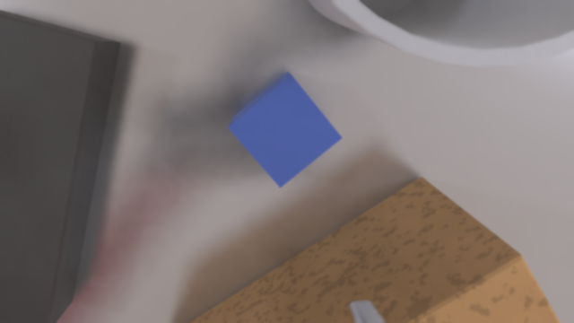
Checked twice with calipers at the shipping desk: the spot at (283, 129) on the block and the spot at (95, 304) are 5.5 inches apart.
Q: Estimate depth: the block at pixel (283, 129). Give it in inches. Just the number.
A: 7.4
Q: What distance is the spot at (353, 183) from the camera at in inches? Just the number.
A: 9.1
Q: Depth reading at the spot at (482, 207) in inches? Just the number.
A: 9.3
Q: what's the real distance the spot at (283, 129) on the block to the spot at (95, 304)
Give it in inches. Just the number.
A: 5.5
